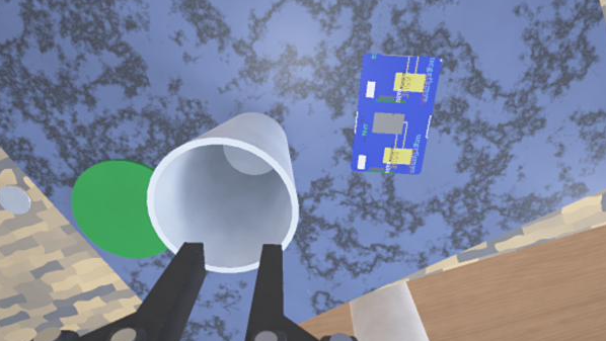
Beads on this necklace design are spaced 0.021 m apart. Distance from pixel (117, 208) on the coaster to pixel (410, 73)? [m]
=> 0.245 m
